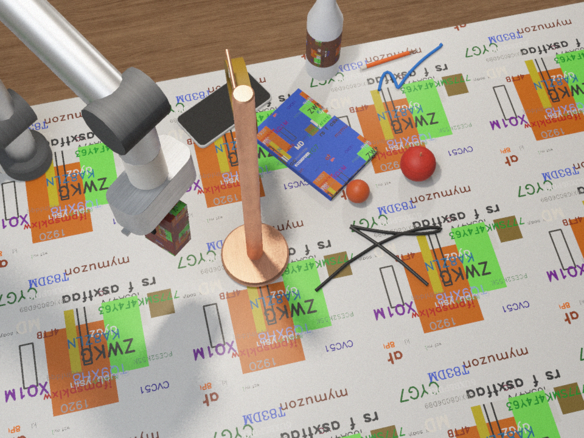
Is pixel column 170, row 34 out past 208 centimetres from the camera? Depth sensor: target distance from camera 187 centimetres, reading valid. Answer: no
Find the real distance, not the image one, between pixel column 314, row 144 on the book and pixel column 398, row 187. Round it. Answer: 12 centimetres
